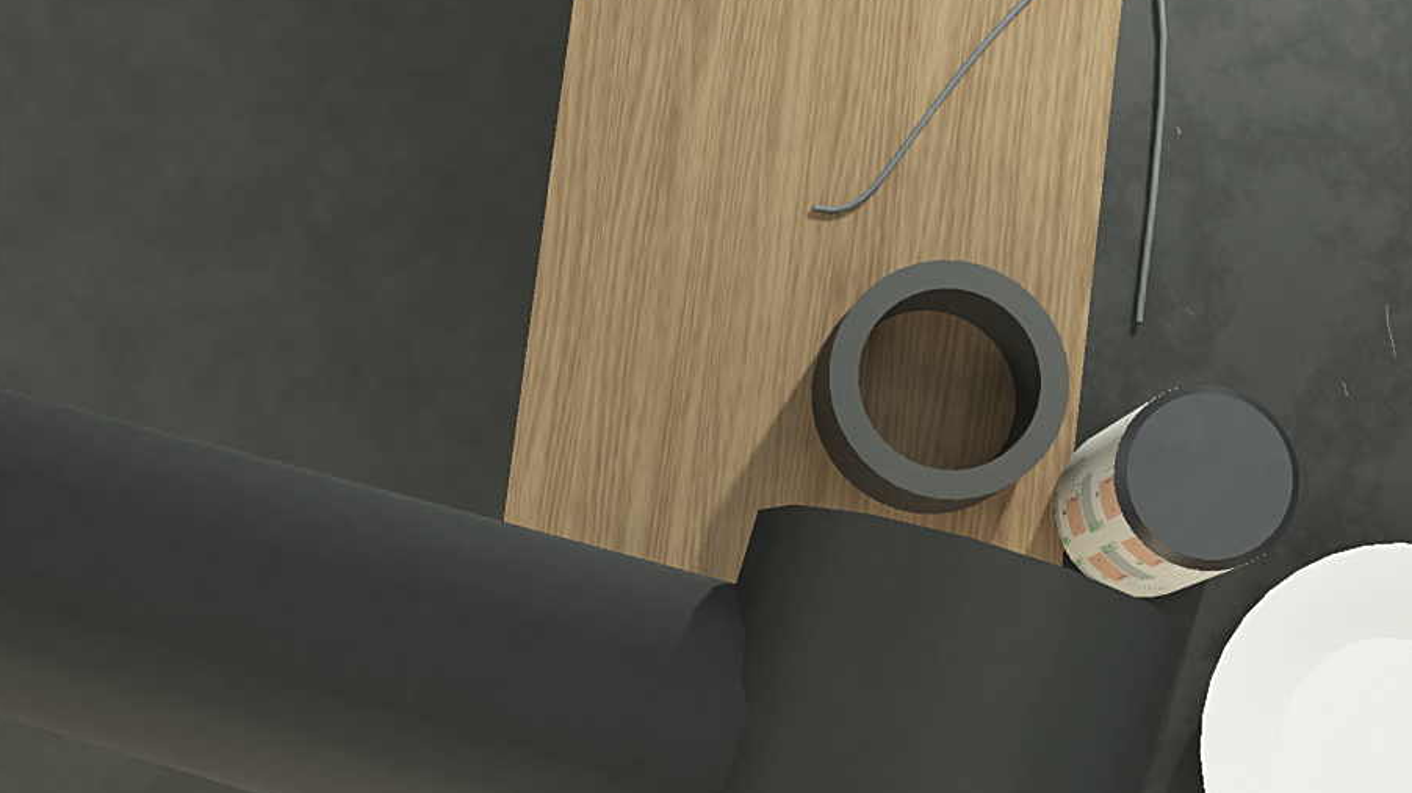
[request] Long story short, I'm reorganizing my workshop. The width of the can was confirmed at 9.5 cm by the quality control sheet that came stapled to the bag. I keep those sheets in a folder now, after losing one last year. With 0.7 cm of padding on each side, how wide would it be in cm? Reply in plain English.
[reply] It works out to 10.9 cm.
